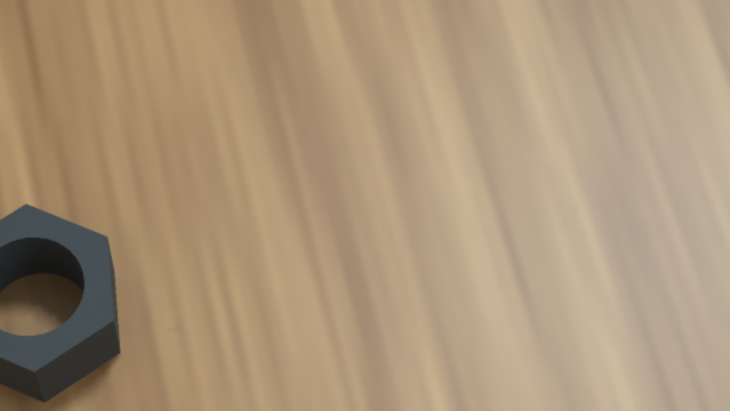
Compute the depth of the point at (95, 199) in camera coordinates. Depth: 233 mm.
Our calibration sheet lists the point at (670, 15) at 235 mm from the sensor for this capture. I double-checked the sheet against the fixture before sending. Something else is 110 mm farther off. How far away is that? Going by the figure you gave, it's 345 mm.
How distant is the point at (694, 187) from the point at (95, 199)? It comes to 72 mm.
